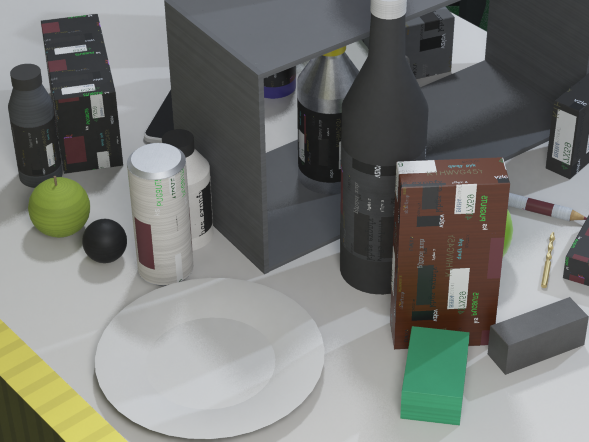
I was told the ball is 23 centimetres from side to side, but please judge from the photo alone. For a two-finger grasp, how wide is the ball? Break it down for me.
Distance from the camera ≈ 138.3 cm
Edge pixels: (82, 240), (126, 240)
Size in the image = 126 − 82 = 44 px
Focal length ≈ 1460 px
Actual size = distance from the camera × size in the image / focal length = 138.3 × 44 / 1460 = 4.2 cm
